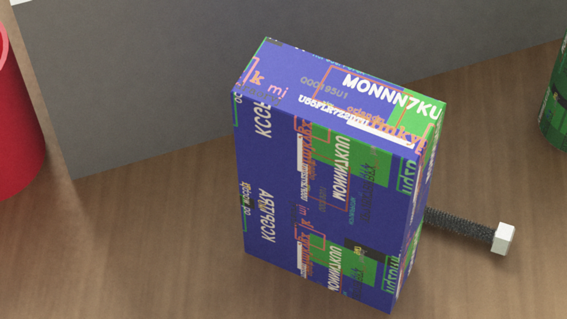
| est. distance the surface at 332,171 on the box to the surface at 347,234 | 5.8 centimeters |
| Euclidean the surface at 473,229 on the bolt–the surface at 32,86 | 31.6 centimeters |
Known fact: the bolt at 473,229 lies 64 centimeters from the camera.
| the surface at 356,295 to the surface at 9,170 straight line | 23 centimeters |
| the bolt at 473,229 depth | 64 centimeters |
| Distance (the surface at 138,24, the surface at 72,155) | 11.9 centimeters |
